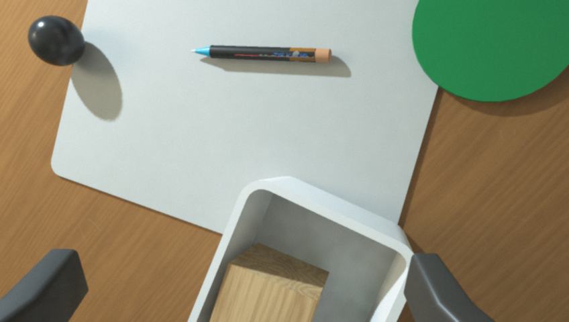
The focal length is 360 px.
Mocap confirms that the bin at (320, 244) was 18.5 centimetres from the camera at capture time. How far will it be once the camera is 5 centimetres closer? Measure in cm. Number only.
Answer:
13.5
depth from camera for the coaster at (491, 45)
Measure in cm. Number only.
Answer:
16.5
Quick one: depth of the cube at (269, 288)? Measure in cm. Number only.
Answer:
14.9
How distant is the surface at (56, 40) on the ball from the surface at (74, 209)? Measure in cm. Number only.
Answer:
10.3
